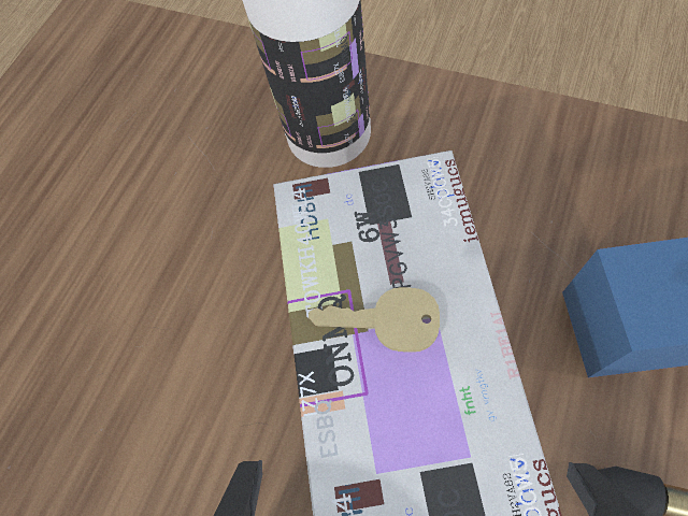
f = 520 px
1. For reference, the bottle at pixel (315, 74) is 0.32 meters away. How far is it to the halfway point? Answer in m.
It works out to 0.16 meters.
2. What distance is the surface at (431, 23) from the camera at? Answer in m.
That's 1.93 meters.
